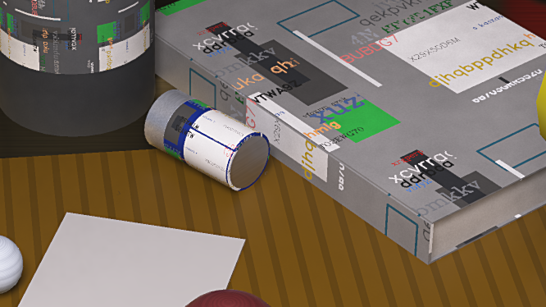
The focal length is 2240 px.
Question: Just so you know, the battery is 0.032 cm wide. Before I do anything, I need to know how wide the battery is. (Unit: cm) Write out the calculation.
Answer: 0.032 cm can't be right, so I'll go by the picture.
Distance from the camera ≈ 117.1 cm
Edge pixels: (192, 167), (221, 112)
Span in pixels = √((221 - 192)² + (167 - 112)²) = 62 px
Real span = distance from the camera × span in pixels / focal length = 117.1 × 62 / 2240 = 3.2 cm
